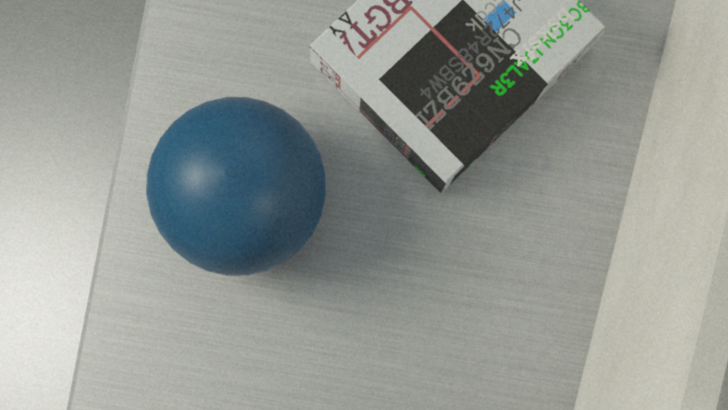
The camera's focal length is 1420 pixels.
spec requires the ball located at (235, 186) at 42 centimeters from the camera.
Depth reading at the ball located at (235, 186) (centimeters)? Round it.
About 50 centimeters

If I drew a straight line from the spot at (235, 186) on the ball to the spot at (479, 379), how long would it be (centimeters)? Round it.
About 13 centimeters

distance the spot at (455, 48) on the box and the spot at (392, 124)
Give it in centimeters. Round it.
About 4 centimeters

